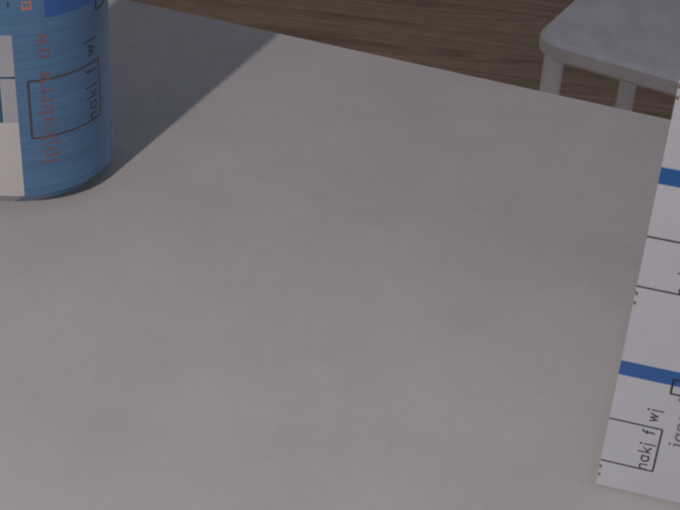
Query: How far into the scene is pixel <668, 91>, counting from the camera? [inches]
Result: 75.7
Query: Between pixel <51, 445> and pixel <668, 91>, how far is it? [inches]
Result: 63.7
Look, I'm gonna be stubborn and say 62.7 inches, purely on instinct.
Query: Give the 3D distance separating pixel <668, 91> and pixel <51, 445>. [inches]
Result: 63.7
